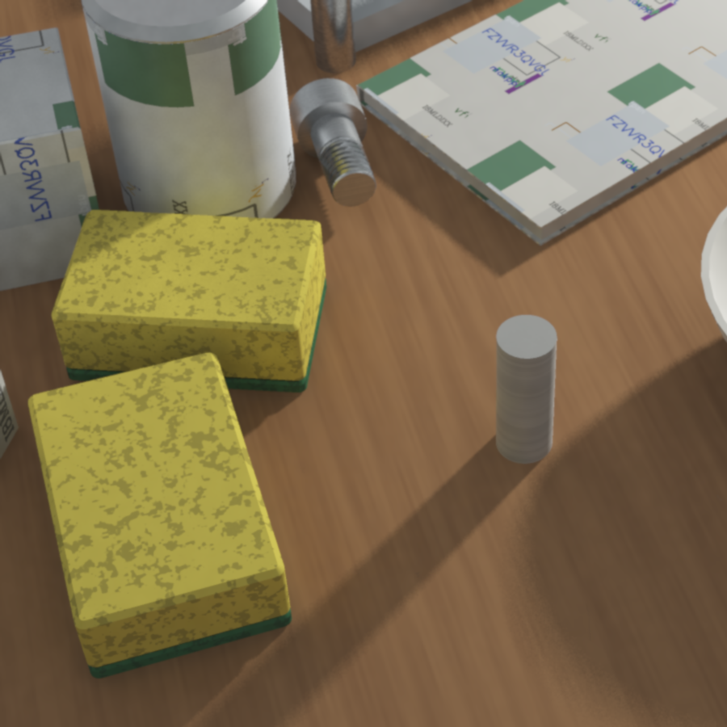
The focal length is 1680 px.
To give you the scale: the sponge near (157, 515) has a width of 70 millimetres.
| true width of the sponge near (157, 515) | 70 millimetres |
